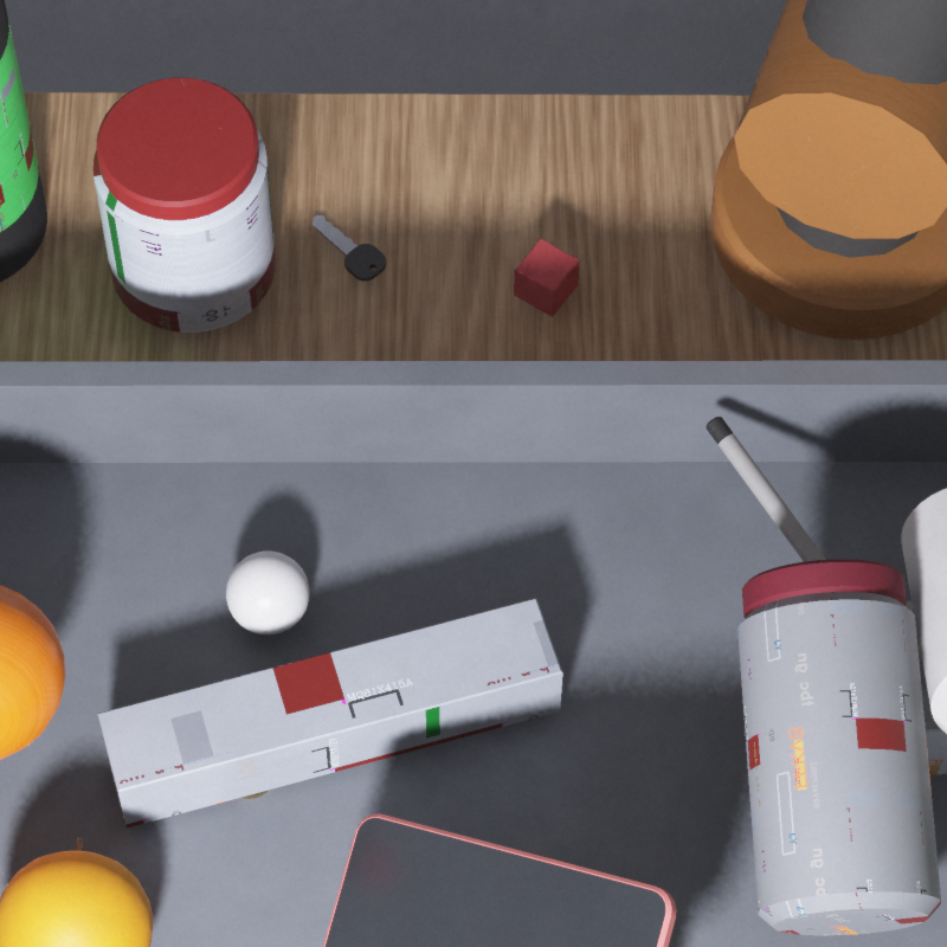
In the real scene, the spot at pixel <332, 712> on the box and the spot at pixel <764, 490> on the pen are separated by 23 cm, point to point.
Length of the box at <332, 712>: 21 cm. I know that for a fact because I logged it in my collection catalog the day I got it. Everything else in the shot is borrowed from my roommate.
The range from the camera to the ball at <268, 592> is 138 cm.
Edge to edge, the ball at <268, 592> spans 4 cm.
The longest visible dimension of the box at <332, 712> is 21 cm.
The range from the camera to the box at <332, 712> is 134 cm.
